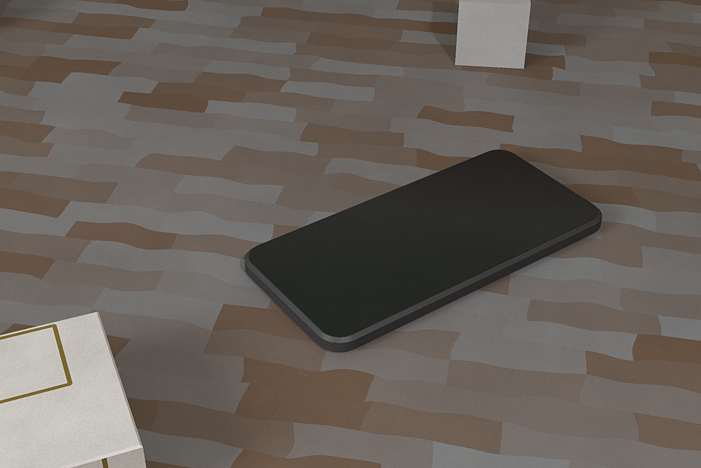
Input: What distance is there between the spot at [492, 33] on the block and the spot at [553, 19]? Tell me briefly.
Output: Somewhere around 8.3 cm.
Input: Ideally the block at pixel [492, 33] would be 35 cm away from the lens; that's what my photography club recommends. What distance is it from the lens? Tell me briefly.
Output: It's about 62.7 cm away.
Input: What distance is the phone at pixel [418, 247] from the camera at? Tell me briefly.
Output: Estimated at 48.4 cm.
